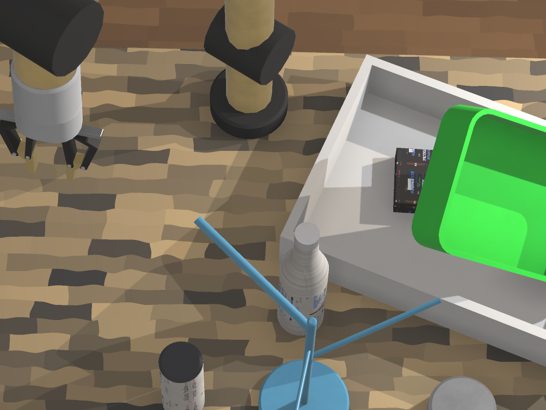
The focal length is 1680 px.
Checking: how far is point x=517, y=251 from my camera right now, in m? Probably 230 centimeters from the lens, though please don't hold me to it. 2.17 m
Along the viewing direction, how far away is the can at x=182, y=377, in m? 1.98 m
